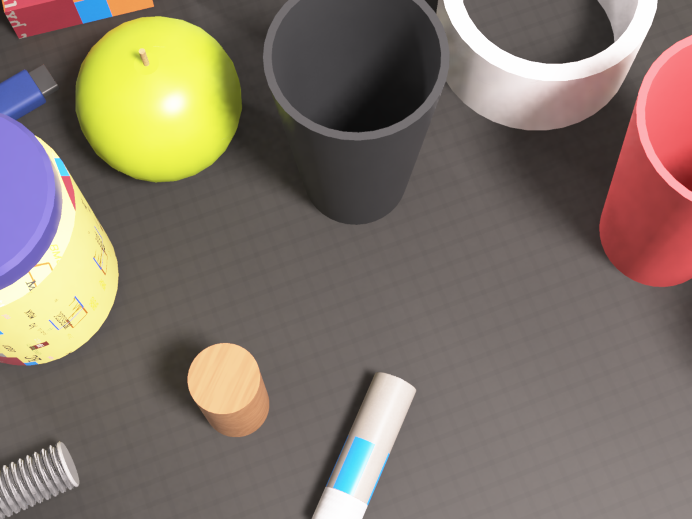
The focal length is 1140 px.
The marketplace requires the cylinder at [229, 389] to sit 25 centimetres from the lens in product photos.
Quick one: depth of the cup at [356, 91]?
47.9 centimetres
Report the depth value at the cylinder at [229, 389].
42.5 centimetres
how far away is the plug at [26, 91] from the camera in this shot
50.9 centimetres
